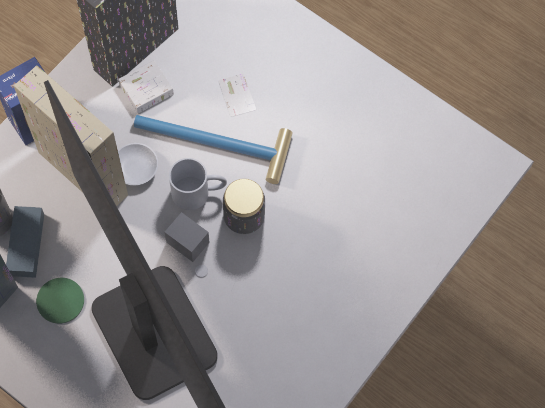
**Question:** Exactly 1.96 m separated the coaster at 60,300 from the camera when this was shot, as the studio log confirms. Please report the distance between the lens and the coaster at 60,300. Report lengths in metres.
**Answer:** 1.96 m

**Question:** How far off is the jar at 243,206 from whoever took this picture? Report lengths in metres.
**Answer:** 1.94 m

